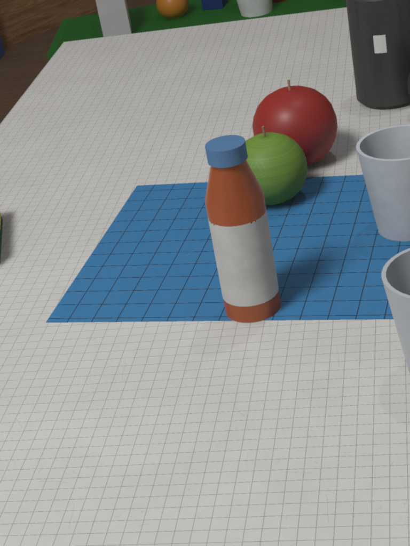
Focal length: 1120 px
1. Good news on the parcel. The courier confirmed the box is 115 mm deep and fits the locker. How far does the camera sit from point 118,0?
About 2152 mm.
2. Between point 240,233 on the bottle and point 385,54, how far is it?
About 423 mm.
